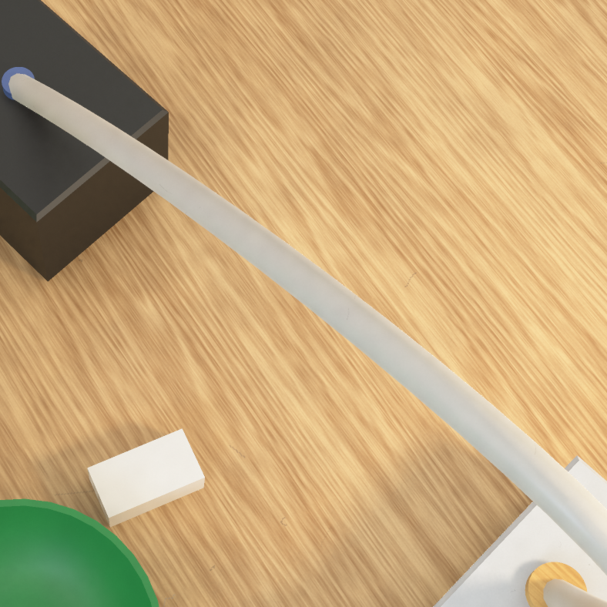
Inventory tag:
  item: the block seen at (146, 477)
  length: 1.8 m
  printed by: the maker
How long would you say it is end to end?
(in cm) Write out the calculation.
1.8 m can't be right, so I'll go by the picture.
Depth ≈ 57.9 cm
Endpoints: (98, 497), (194, 457)
Size in the image = √((194 - 98)² + (497 - 457)²) = 104 px
Focal length ≈ 1310 px
Actual size = depth · size in the image / focal length = 57.9 · 104 / 1310 = 4.6 cm
